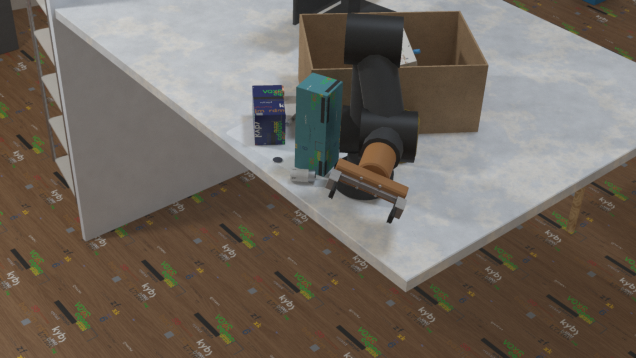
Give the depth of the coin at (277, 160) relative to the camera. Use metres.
1.95
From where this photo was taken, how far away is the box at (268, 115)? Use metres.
1.95
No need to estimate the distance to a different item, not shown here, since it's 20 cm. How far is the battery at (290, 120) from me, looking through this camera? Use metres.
2.06
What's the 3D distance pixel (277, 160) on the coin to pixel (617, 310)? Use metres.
1.37
